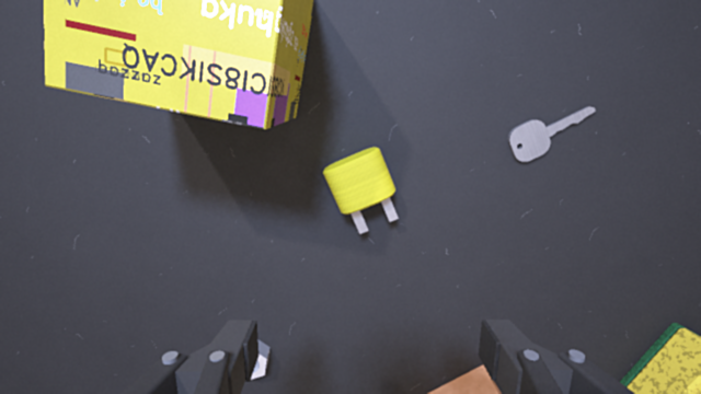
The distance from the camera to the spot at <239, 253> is 26.2 centimetres.
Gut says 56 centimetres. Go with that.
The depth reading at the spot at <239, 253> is 26.2 centimetres.
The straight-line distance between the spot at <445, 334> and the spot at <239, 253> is 17.3 centimetres.
